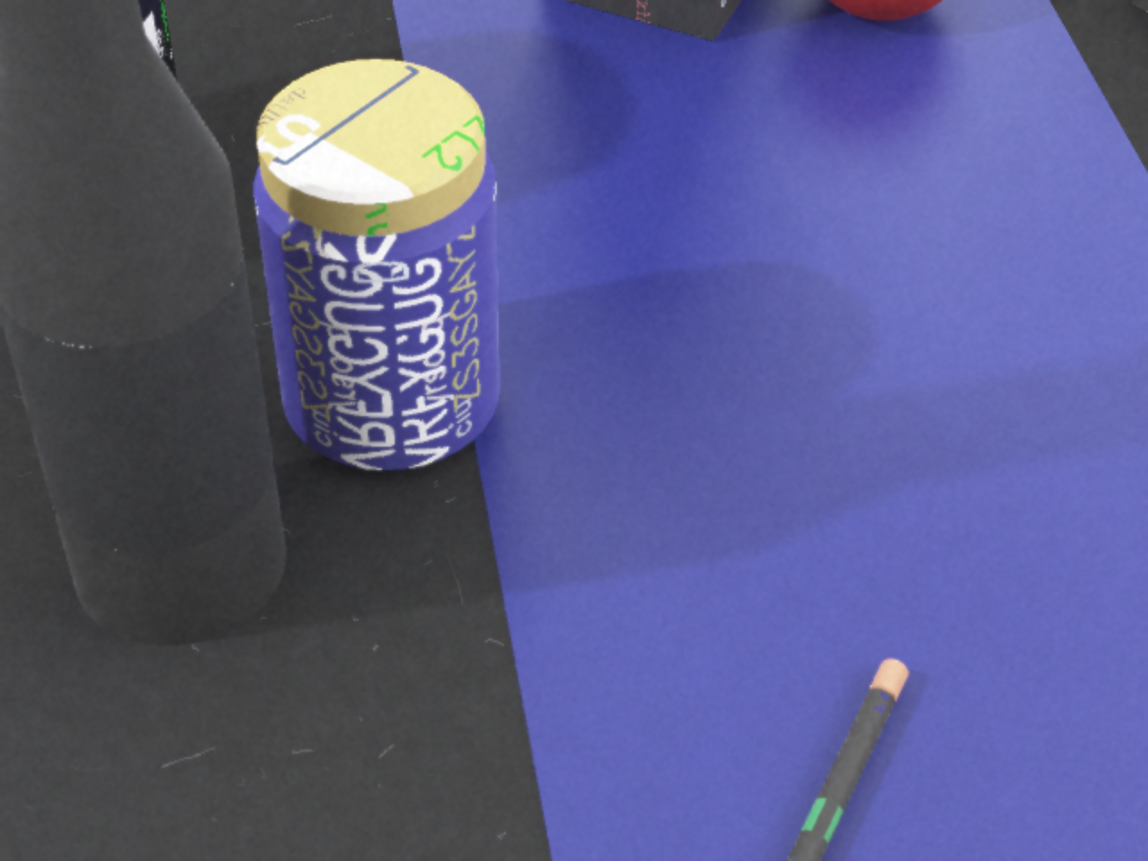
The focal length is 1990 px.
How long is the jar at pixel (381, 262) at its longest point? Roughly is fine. 12 centimetres, roughly.
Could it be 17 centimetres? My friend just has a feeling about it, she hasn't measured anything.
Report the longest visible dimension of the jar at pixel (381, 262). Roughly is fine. Roughly 12 centimetres at its longest.
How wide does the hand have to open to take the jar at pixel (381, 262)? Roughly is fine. About 6 centimetres across.
